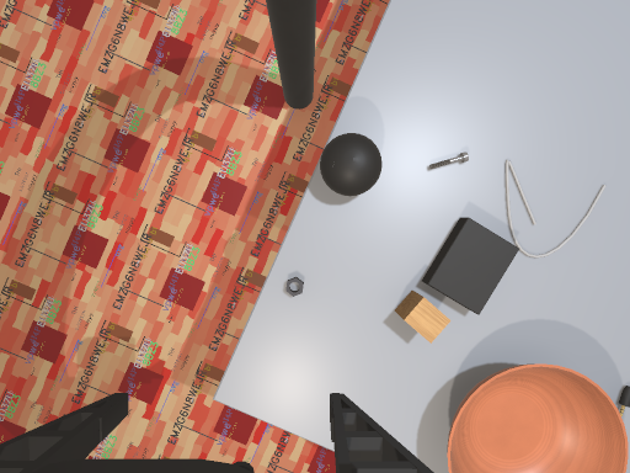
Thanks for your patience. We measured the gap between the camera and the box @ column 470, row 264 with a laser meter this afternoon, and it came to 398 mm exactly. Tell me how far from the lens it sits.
398 mm

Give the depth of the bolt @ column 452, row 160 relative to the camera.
410 mm

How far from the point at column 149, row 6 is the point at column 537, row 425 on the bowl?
1351 mm

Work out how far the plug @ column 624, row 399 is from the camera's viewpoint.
422 mm

